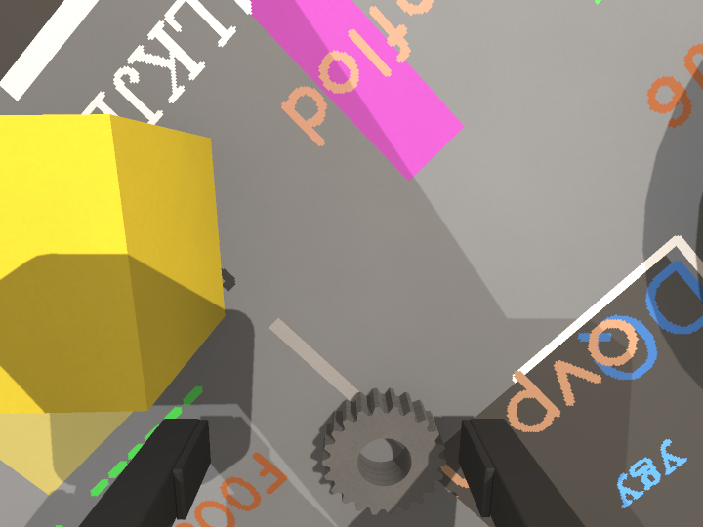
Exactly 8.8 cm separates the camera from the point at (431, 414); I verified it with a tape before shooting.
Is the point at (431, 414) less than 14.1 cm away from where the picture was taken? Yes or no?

Yes

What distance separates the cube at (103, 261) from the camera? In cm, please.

4.7 cm

